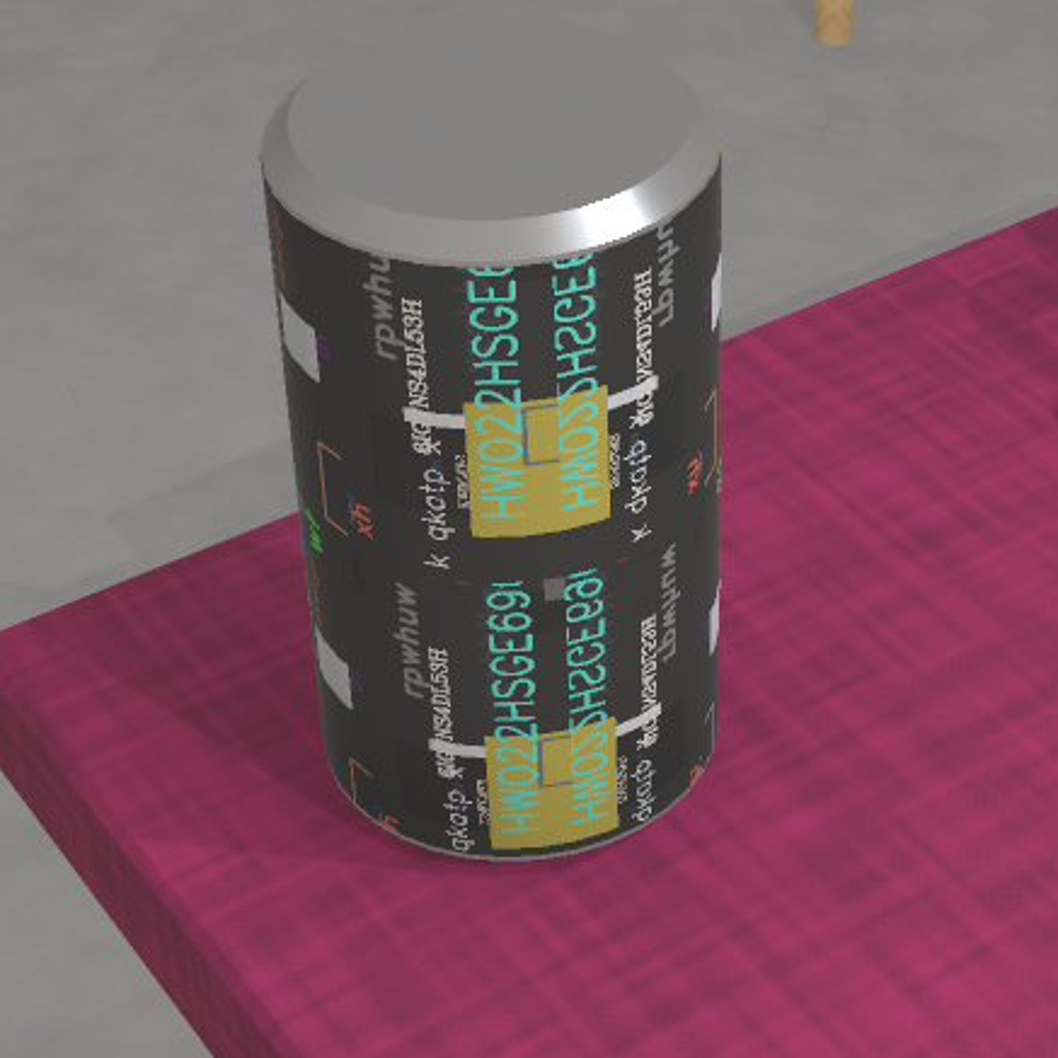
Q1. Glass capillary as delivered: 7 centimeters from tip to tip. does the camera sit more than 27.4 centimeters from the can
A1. Yes

